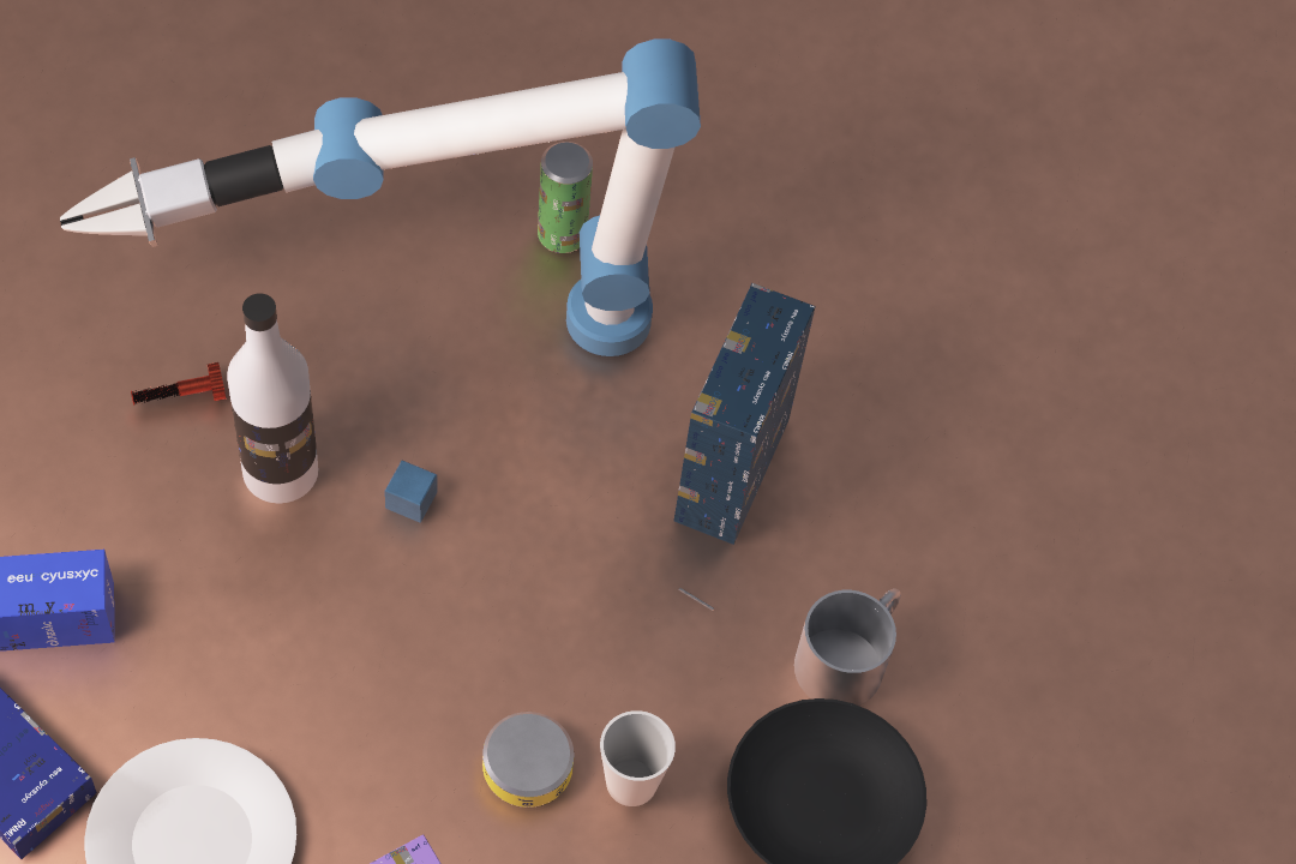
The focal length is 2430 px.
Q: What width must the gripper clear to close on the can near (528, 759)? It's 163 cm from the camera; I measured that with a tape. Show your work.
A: Distance = 163.0 cm (as stated)
Edge pixels: (483, 759), (573, 759)
Apparent span = 573 - 483 = 90 px
Physical span = distance · apparent span / focal length = 163.0 · 90 / 2430 = 6.0 cm
